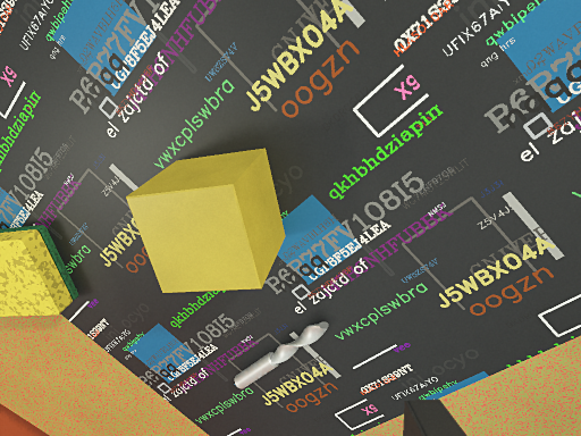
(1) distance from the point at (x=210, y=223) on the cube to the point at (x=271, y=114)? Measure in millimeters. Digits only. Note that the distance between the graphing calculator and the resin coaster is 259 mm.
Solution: 71
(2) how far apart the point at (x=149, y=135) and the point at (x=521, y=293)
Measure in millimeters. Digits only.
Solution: 236
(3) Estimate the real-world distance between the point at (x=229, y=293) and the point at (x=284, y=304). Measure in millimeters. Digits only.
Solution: 39
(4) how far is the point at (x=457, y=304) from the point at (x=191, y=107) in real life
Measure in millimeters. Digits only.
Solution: 196
